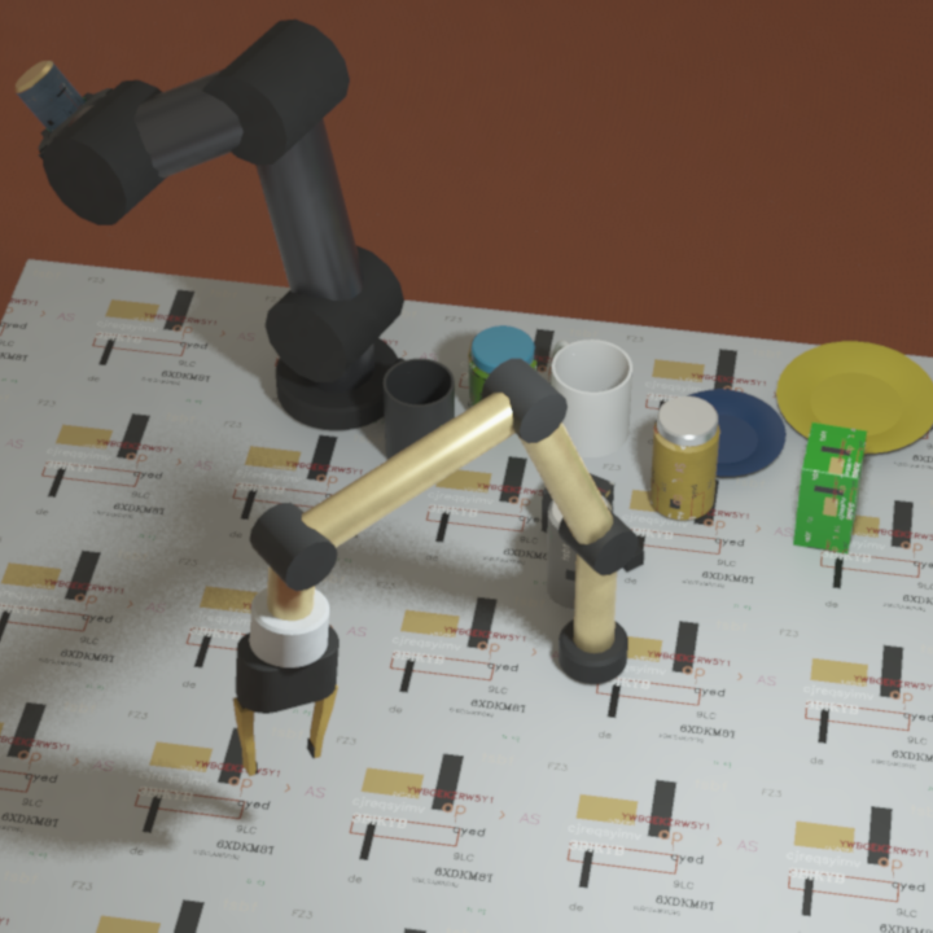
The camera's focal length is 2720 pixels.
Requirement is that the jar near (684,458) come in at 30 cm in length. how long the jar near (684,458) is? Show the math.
Depth ≈ 292.3 cm
Endpoints: (681, 519), (688, 396)
Apparent size = sqrt((688 - 681)^2 + (519 - 396)^2) = 123 px
Actual size = depth * apparent size / focal length = 292.3 * 123 / 2720 = 13.2 cm
